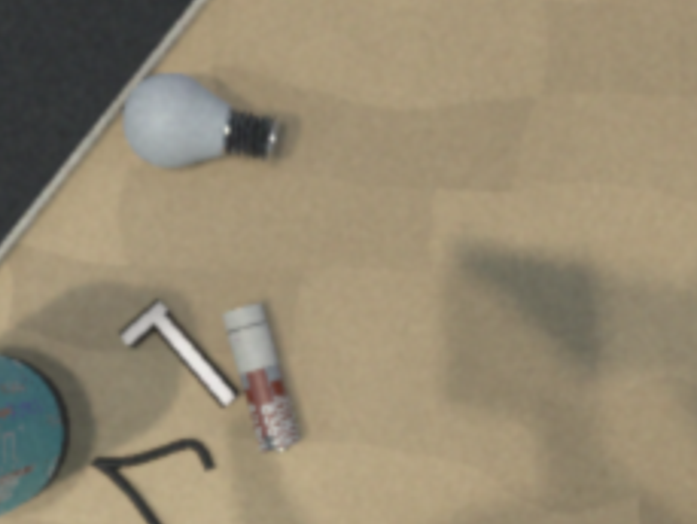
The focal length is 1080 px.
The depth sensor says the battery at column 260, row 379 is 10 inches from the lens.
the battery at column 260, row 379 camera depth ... 10 inches
